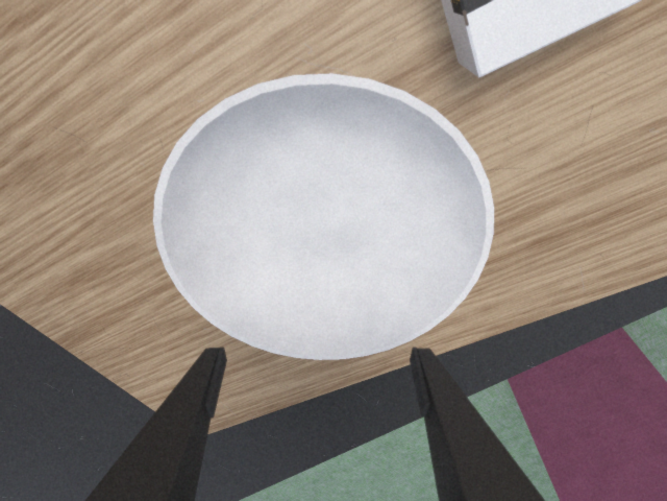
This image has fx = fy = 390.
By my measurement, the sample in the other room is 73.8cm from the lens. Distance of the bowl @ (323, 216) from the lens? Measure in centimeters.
19.6cm
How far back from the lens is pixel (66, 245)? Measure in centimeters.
21cm
